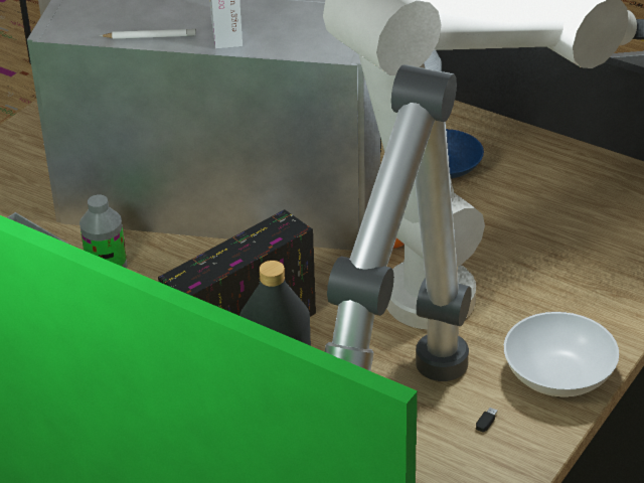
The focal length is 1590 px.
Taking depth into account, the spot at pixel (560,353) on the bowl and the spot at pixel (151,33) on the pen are 0.75 m apart.
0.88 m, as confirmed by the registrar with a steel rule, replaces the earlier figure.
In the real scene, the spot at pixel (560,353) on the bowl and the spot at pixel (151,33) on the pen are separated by 0.88 m, point to point.
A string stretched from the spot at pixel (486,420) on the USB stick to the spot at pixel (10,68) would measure 3.22 m.
